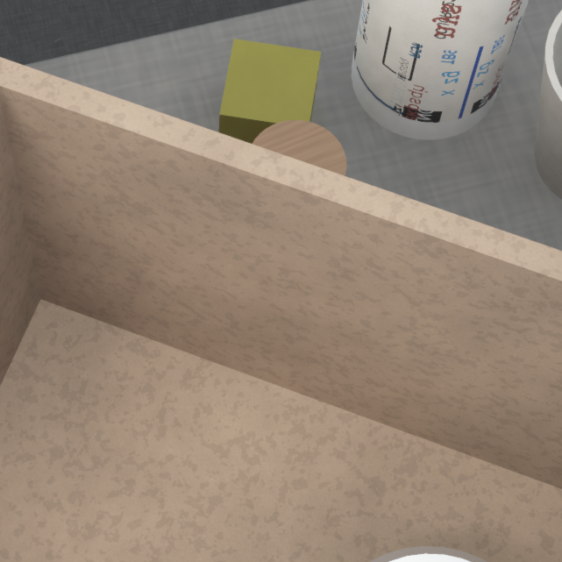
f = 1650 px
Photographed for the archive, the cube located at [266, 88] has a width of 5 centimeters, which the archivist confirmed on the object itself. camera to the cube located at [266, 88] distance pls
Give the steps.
Actual span ≈ 5.0 cm (your figure)
Opposite edges: (225, 88), (313, 101)
Span in pixels = √((313 − 225)² + (101 − 88)²) = 89 px
Depth = focal length × actual span ÷ span in pixels = 1650 × 5.0 ÷ 89 = 92.7 cm
